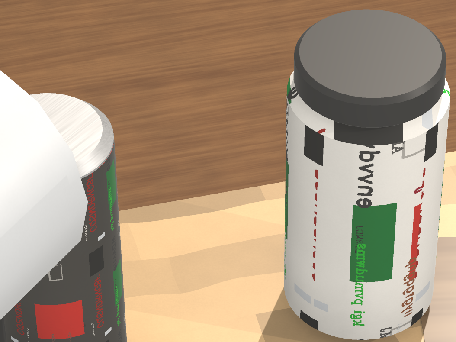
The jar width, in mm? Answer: 64 mm.
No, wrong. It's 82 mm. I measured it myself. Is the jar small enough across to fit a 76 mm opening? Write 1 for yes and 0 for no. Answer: 0
